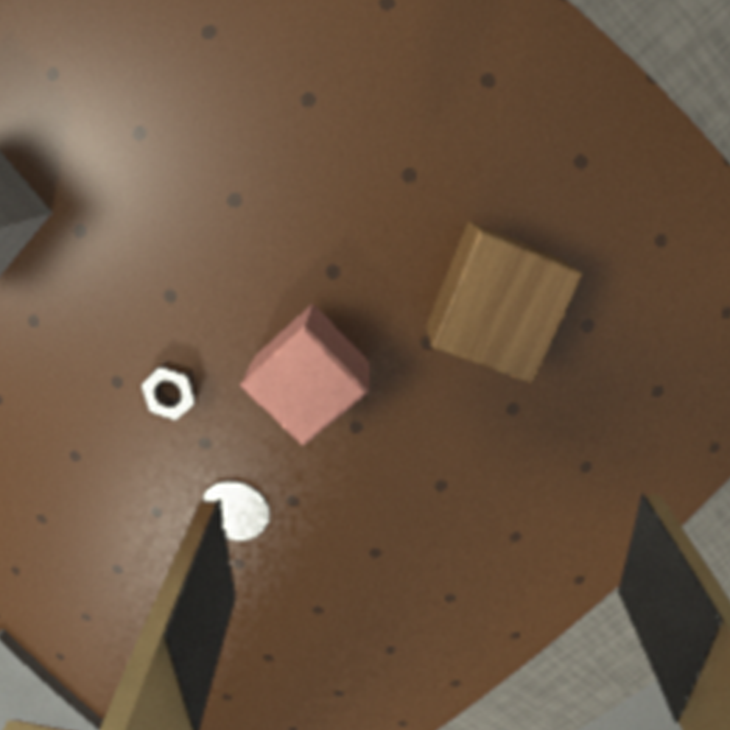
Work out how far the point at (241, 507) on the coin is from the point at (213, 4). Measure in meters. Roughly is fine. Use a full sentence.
Going straight from the point at (241, 507) on the coin to the point at (213, 4) covers 0.17 m.
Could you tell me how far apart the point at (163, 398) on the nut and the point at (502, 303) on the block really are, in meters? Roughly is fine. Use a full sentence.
The direct distance between the point at (163, 398) on the nut and the point at (502, 303) on the block works out to 0.12 m.
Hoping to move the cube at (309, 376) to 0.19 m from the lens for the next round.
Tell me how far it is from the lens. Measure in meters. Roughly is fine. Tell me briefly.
The depth at the cube at (309, 376) is 0.18 m.
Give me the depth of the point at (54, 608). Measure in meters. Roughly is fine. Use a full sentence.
Seen from the camera, the point at (54, 608) lies at a depth of 0.25 m.
